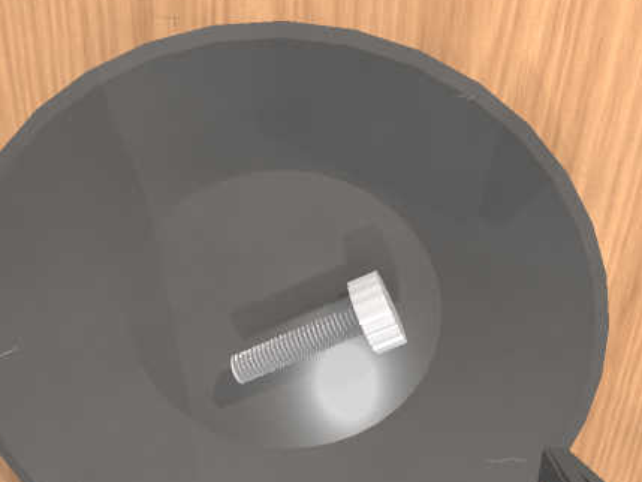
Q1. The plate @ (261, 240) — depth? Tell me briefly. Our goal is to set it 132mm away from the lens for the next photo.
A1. The scene depth at the plate @ (261, 240) is 136mm.

